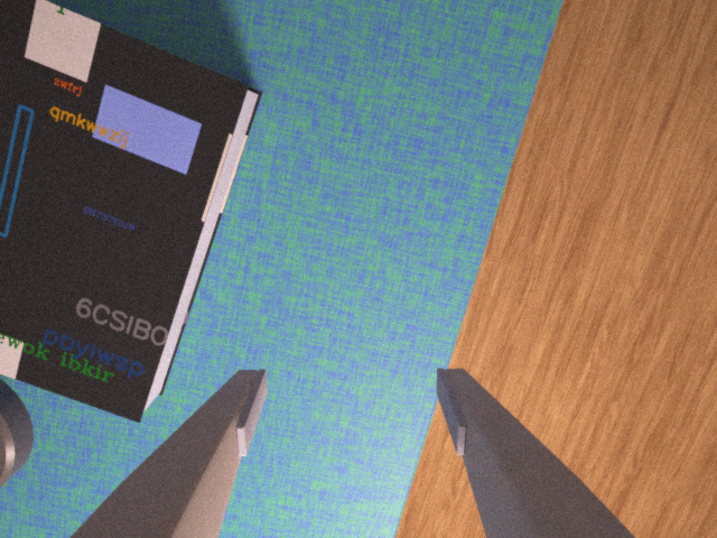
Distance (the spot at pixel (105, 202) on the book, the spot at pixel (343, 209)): 121 mm.
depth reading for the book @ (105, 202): 239 mm.
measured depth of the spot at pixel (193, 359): 294 mm.
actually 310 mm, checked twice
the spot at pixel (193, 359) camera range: 310 mm.
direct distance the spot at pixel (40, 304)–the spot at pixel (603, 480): 1173 mm.
